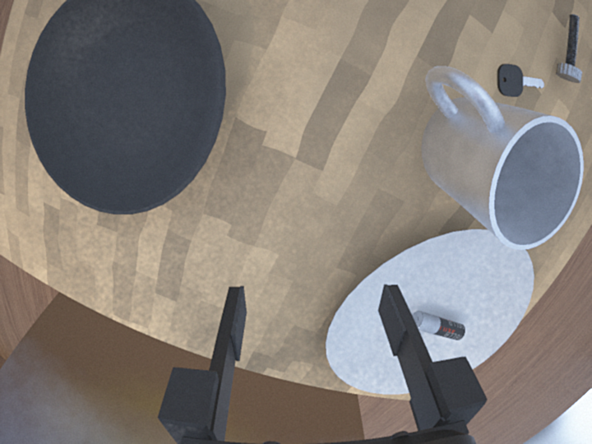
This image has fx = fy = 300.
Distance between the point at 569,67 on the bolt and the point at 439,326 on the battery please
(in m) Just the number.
0.259
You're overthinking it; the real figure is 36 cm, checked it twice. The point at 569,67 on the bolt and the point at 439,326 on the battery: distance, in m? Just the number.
0.36
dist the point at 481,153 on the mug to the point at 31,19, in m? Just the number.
0.474
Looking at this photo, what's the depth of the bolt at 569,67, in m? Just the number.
0.196
